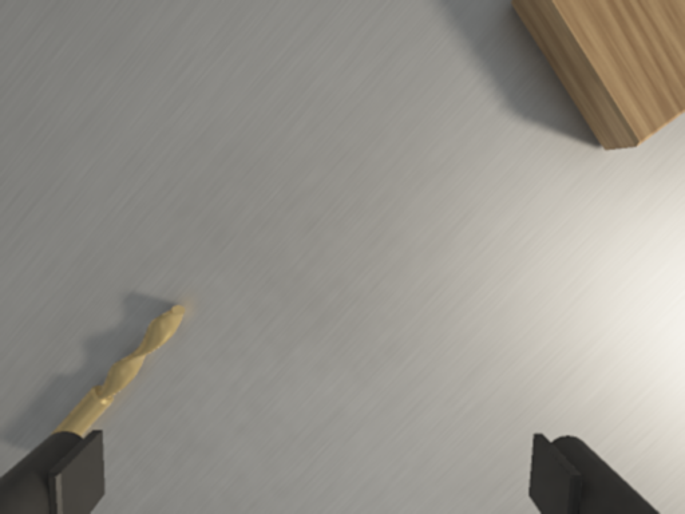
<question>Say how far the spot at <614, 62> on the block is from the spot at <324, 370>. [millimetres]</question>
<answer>152 mm</answer>
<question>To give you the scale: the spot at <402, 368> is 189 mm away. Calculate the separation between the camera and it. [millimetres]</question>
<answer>189 mm</answer>
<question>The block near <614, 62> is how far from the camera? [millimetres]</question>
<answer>151 mm</answer>
